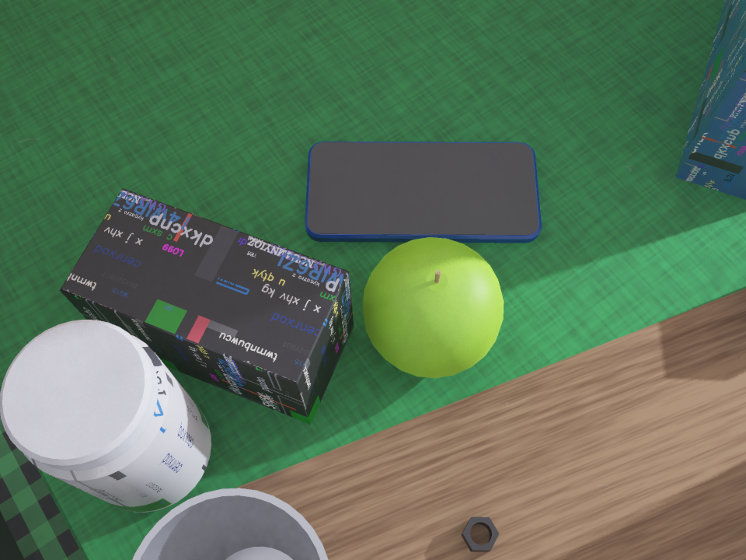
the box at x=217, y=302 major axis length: 142 mm.
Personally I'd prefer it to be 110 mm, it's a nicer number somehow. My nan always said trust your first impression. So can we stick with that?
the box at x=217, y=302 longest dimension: 142 mm.
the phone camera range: 478 mm.
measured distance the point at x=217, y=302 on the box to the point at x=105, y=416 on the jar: 84 mm.
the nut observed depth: 397 mm.
